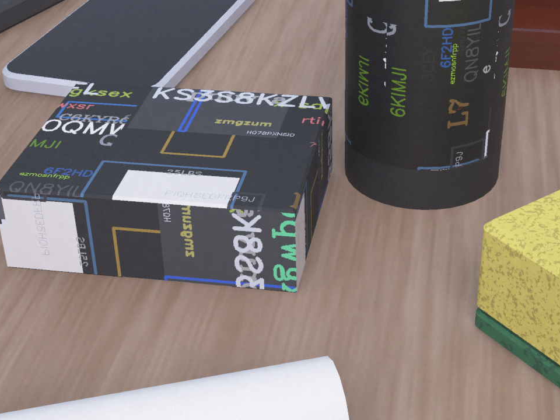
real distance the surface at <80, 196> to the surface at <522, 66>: 211 mm
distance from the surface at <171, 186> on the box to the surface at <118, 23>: 179 mm
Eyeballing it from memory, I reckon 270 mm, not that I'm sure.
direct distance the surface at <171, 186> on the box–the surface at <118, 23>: 179 mm
